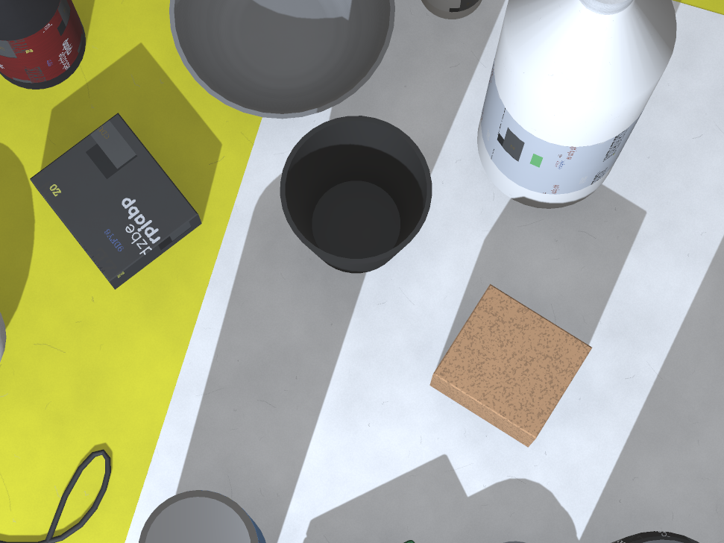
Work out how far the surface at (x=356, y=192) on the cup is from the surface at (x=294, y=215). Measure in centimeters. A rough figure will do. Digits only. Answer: 9
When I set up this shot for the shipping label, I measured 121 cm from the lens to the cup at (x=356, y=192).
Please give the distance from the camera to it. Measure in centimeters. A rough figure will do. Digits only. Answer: 121
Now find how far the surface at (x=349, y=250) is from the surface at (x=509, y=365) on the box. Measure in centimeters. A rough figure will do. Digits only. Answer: 13
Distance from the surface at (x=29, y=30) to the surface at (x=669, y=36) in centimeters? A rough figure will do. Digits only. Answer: 37
